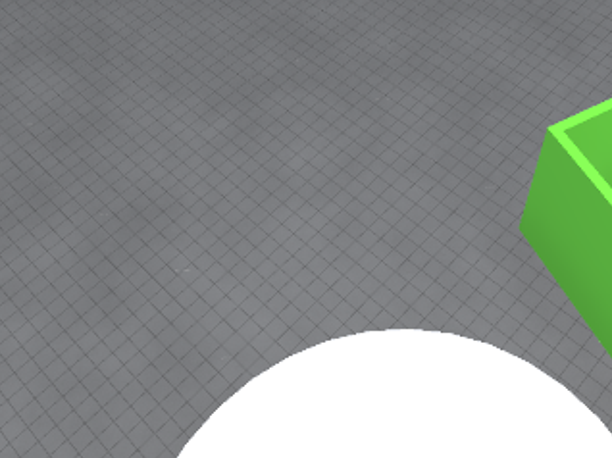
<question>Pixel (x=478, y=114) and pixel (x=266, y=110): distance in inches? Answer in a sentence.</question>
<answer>Between pixel (x=478, y=114) and pixel (x=266, y=110), the distance is 5.6 inches.</answer>
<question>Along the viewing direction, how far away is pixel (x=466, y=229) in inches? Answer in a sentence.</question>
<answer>Pixel (x=466, y=229) is at a depth of 12 inches.</answer>
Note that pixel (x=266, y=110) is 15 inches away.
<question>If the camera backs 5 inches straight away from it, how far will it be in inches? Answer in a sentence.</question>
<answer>That comes to 20 inches.</answer>
